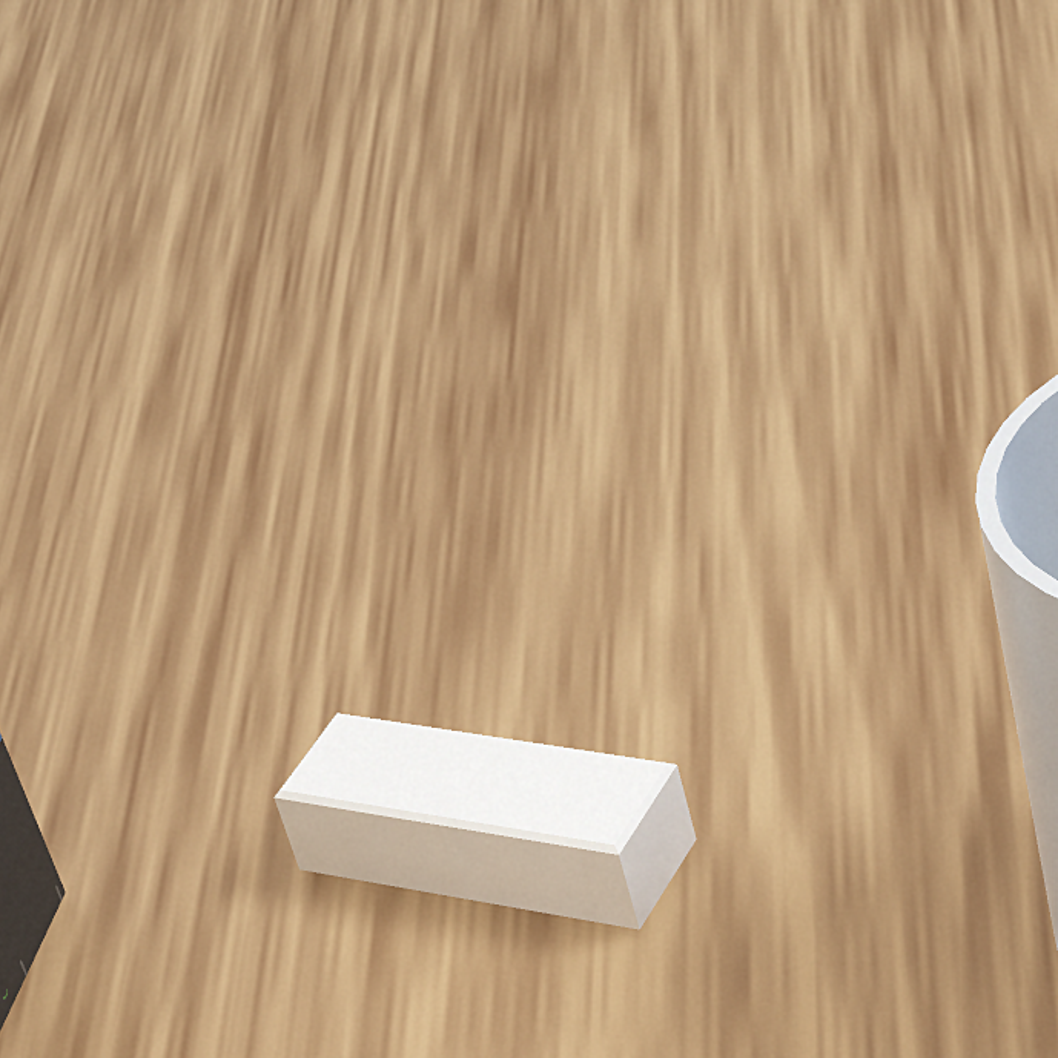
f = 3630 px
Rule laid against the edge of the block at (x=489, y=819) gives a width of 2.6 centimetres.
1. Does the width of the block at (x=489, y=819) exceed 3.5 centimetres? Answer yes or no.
No.
